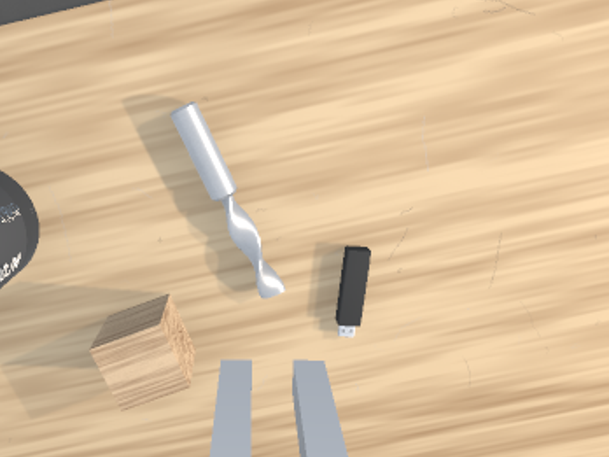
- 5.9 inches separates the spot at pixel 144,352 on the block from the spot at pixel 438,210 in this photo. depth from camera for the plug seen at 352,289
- 9.6 inches.
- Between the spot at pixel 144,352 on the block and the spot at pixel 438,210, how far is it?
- 5.9 inches.
